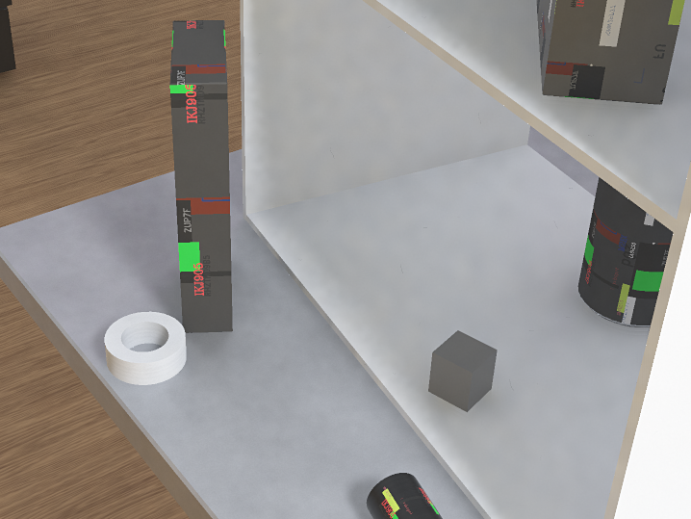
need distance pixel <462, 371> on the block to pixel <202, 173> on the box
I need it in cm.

~20.6 cm

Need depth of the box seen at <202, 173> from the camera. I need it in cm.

The box seen at <202, 173> sits about 71.2 cm away.

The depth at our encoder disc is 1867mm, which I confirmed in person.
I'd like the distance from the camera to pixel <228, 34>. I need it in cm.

About 262.3 cm from the camera.

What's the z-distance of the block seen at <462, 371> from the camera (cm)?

The depth is 71.1 cm.

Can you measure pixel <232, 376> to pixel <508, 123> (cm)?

Somewhere around 37.6 cm.

